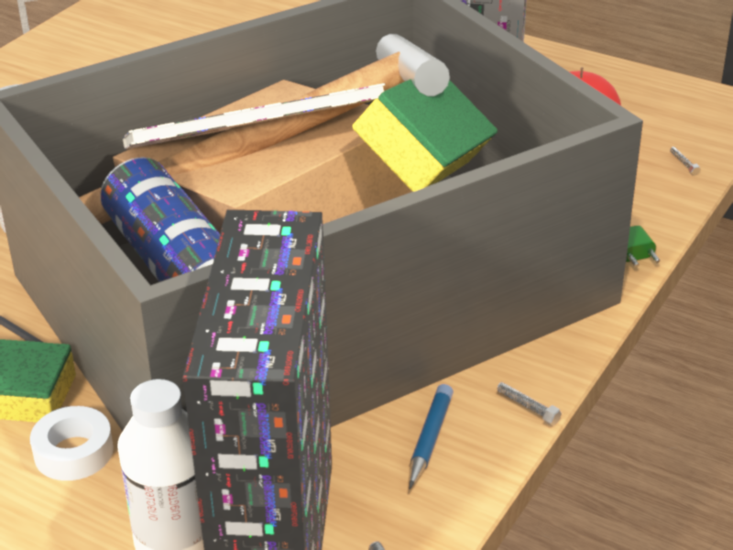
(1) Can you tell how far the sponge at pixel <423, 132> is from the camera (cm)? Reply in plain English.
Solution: Relative to the camera, the sponge at pixel <423, 132> sits at a depth of 97.5 cm.
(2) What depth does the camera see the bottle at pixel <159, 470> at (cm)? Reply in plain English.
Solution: The range from the camera to the bottle at pixel <159, 470> is 84.9 cm.
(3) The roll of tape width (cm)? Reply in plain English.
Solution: Measured across, the roll of tape comes to 5.4 cm.
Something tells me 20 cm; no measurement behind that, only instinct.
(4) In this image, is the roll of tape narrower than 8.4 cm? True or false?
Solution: True.
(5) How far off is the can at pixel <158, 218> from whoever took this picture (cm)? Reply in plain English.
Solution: The depth of the can at pixel <158, 218> is 95.4 cm.
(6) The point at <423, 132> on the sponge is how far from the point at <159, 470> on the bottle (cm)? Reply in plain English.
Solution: The point at <159, 470> on the bottle and the point at <423, 132> on the sponge are 30.3 cm apart.
